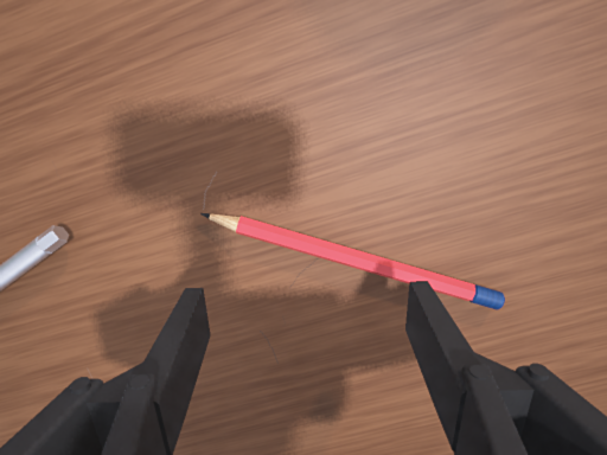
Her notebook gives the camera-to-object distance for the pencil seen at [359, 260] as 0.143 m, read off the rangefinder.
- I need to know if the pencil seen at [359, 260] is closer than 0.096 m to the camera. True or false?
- False.
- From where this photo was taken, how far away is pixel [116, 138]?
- 0.143 m.
